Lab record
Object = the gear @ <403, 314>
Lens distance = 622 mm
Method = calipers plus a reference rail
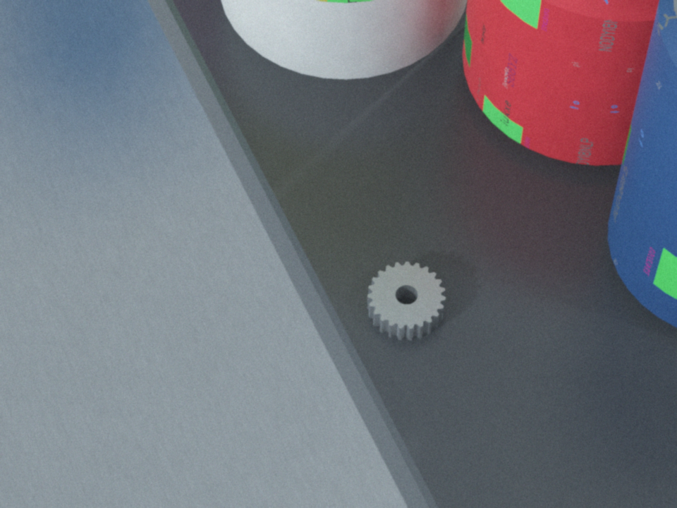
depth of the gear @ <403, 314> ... 622 mm.
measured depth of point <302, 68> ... 685 mm.
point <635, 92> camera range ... 619 mm.
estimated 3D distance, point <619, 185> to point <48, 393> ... 927 mm.
